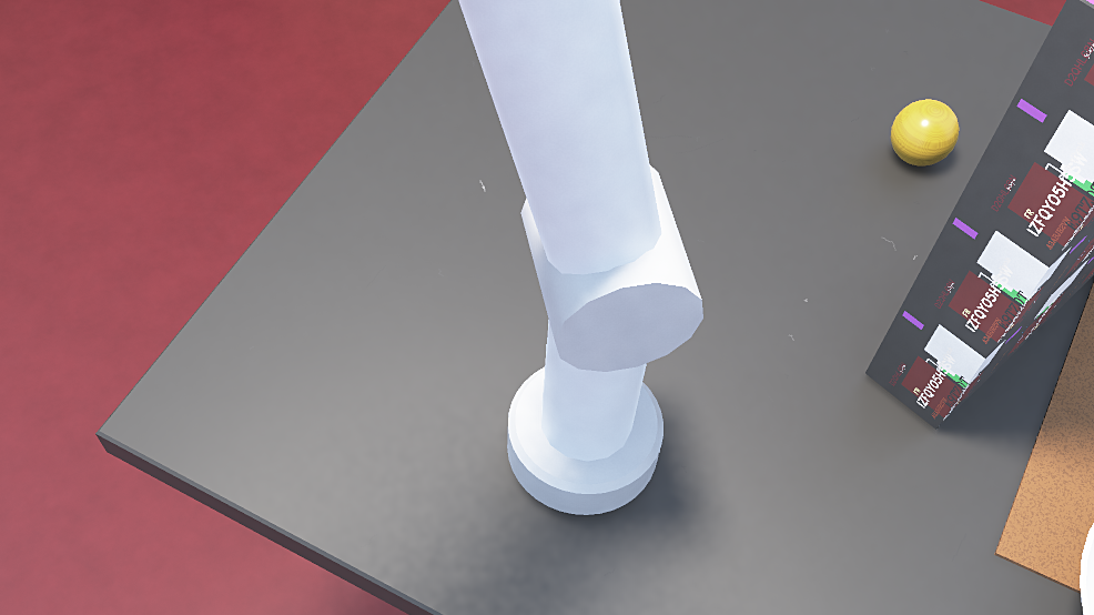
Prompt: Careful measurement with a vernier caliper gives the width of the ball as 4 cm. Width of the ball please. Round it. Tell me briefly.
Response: No need to estimate: it's 4 cm.

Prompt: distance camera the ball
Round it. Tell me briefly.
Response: The camera is 73 cm from the ball.

